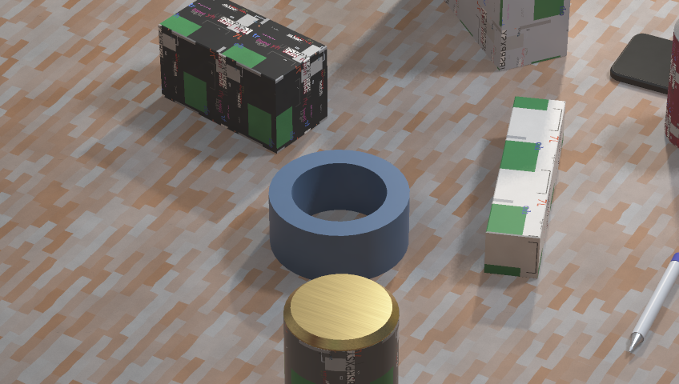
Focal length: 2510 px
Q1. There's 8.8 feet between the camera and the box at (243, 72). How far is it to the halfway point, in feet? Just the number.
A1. 4.4

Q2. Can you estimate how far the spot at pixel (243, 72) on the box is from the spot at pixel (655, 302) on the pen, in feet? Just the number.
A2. 1.7

